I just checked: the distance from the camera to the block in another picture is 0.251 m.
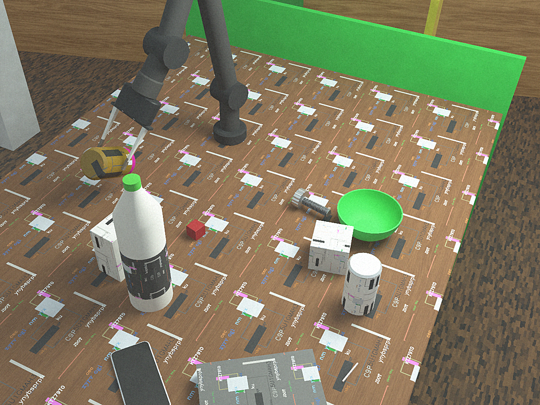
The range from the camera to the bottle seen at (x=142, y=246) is 1.056 m.
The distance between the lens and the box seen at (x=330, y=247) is 1.225 m.
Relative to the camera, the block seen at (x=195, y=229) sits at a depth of 1.315 m.
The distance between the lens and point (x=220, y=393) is 1.016 m.
